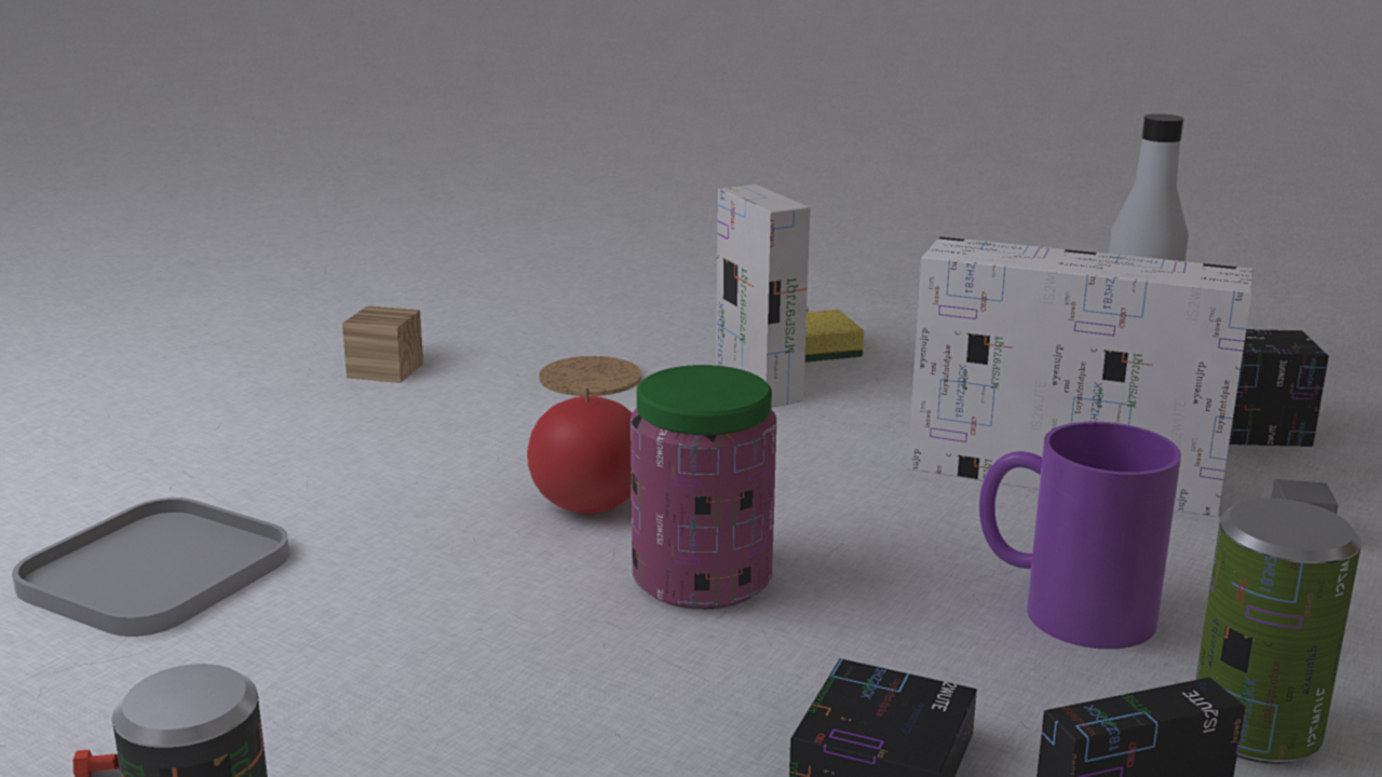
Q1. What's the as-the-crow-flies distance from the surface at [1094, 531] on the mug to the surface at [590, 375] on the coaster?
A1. 53.6 centimeters.

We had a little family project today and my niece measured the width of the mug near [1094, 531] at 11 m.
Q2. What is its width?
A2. About 11.3 centimeters, going by the photo. Is 11 m a typo?

